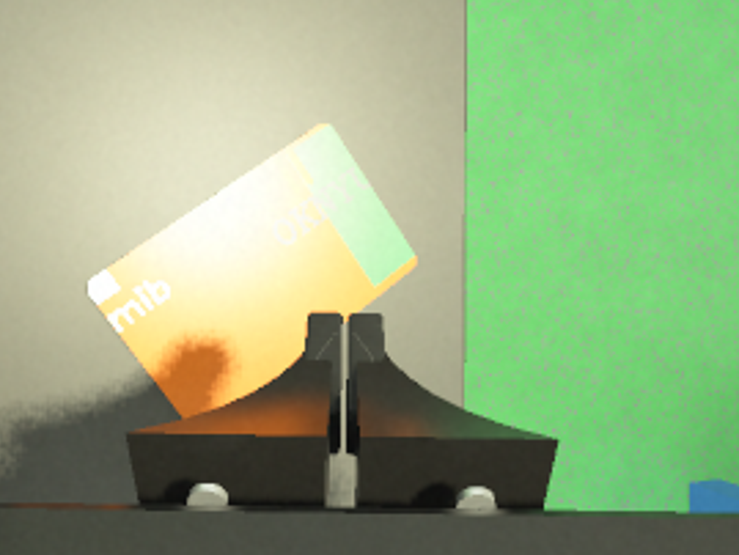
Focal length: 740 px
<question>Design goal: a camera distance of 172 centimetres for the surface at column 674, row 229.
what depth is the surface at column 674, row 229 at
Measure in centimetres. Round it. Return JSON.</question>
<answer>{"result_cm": 139}</answer>
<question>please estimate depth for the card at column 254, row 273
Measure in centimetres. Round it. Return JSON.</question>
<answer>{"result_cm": 22}</answer>
